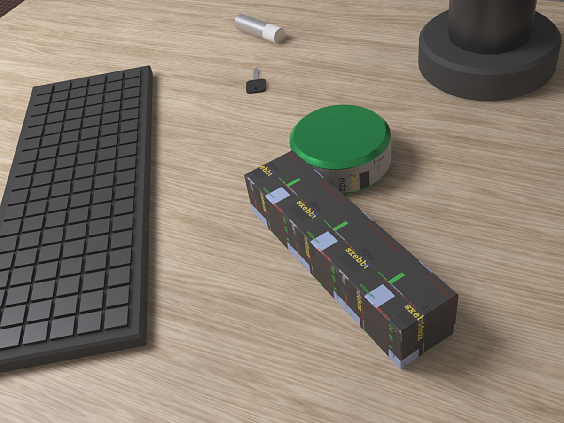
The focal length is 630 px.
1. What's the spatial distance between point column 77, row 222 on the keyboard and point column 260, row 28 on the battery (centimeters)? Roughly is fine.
~32 centimetres.
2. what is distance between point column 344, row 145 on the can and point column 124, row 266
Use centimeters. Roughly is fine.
~20 centimetres.
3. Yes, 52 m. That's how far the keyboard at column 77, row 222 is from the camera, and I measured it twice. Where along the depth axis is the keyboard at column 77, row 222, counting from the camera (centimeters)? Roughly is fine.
Roughly 52 centimetres. The 52 m figure must have the wrong number or unit.
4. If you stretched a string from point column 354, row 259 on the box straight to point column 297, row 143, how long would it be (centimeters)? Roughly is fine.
~14 centimetres.
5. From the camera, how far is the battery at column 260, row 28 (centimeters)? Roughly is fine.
~71 centimetres.
